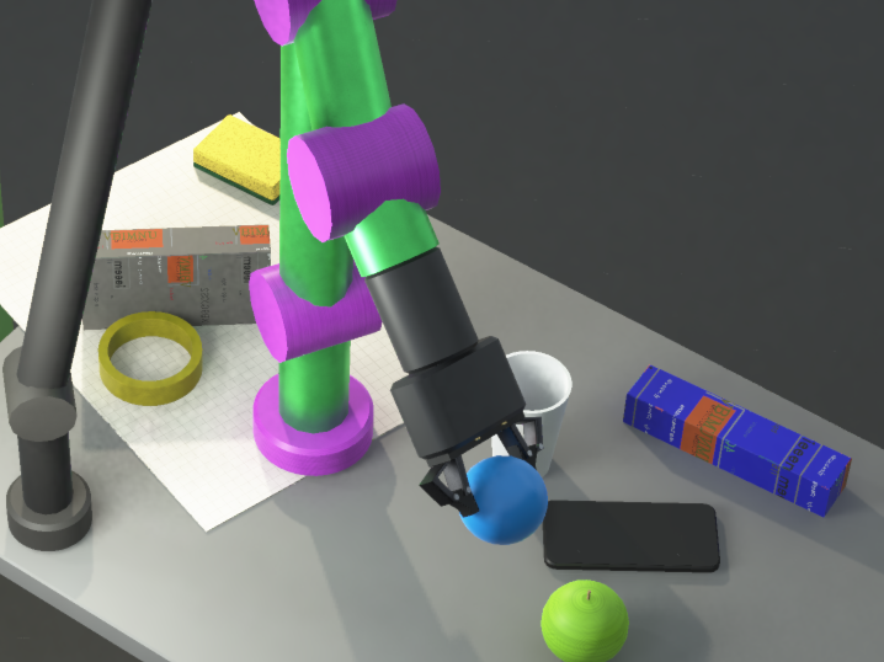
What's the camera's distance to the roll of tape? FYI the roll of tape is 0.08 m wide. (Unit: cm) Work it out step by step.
Real size = 8.0 cm (from the question)
Opposite edges: (99, 358), (202, 358)
Apparent size = 202 − 99 = 103 px
Focal length ≈ 2950 px
Distance from the camera = focal length × real size / apparent size = 2950 × 8.0 / 103 = 229.1 cm
